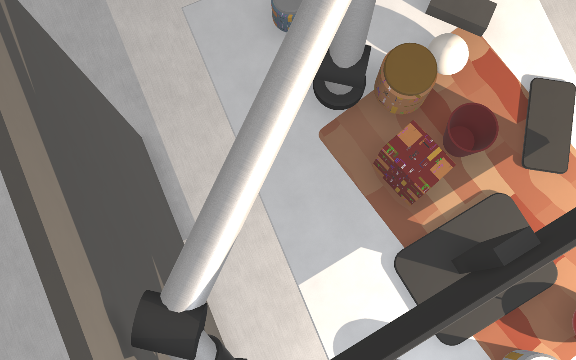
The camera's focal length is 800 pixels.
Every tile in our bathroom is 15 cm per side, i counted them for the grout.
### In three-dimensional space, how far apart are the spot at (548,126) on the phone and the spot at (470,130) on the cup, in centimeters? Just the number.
12.7

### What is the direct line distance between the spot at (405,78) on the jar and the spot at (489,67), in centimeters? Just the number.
20.8

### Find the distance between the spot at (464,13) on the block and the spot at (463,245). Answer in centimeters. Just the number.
37.3

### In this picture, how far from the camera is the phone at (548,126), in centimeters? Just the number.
130.3

